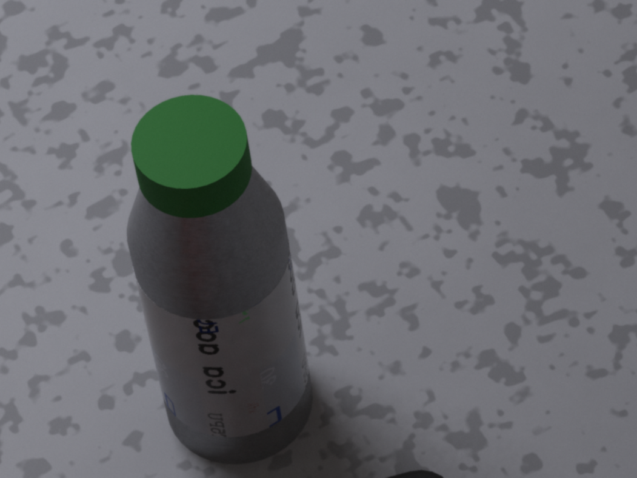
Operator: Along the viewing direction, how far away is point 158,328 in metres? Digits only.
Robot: 0.881
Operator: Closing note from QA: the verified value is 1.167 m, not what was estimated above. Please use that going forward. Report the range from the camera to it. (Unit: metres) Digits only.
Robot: 1.167
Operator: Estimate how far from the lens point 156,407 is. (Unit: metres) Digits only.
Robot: 1.245
